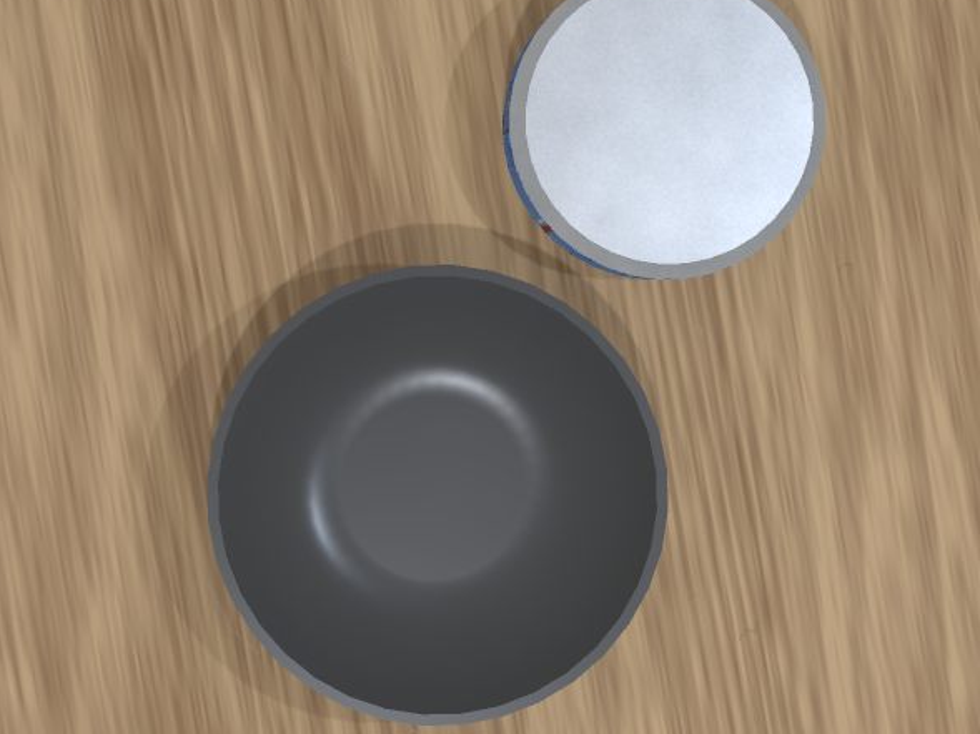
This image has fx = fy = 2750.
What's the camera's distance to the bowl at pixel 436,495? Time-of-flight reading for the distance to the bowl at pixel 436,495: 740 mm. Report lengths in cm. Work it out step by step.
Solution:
Distance from the camera ≈ 74.0 cm (as stated)
There's nothing to calculate: the depth is 74.0 cm.
